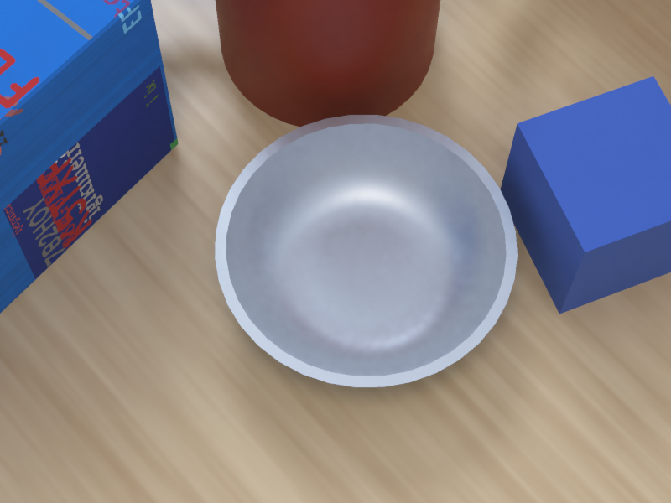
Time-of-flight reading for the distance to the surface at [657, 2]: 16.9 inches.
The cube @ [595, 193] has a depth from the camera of 13.9 inches.
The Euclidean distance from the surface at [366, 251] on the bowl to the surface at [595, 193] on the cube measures 2.7 inches.
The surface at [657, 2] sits 16.9 inches from the camera.
